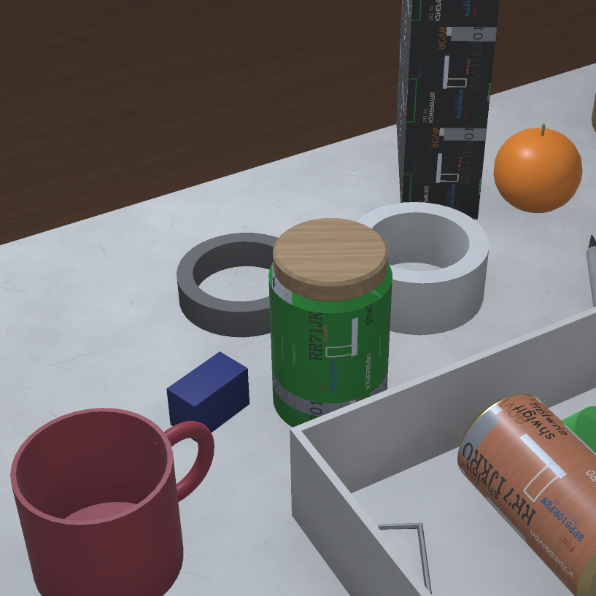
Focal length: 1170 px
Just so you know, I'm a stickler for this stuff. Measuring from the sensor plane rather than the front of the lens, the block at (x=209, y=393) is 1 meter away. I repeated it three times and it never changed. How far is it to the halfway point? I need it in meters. That would be 0.5 m.
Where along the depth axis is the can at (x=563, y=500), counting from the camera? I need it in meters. The depth is 0.847 m.
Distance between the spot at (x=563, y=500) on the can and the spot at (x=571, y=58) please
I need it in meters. I get 3.125 m.
